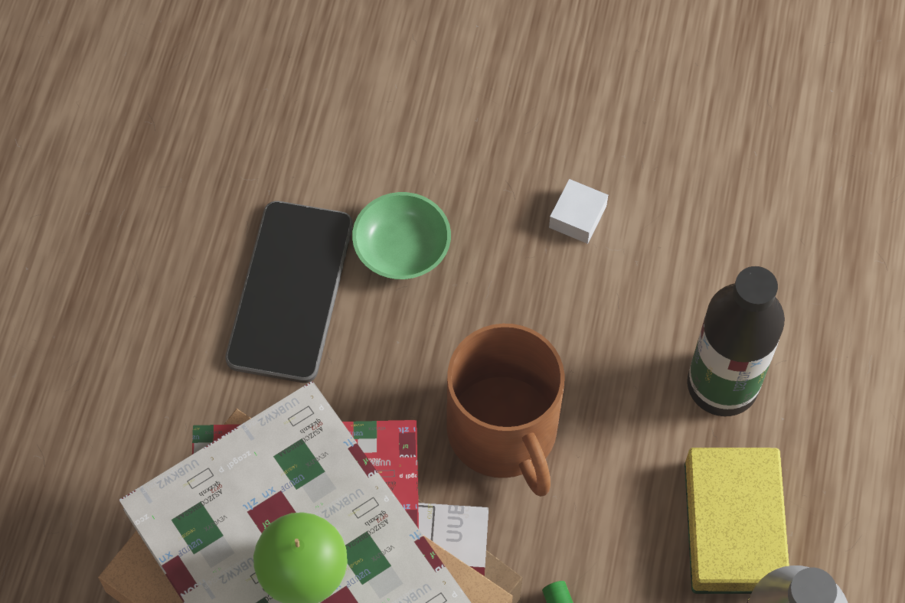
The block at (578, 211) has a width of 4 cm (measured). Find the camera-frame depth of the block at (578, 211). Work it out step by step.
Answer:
Actual size ~ 4.0 cm (as stated)
Edge pixels: (557, 202), (598, 219)
Apparent size = sqrt((598 - 557)**2 + (219 - 202)**2) = 44 px
Focal length ~ 1910 px
Distance = focal length * actual size / apparent size = 1910 * 4.0 / 44 = 173.6 cm
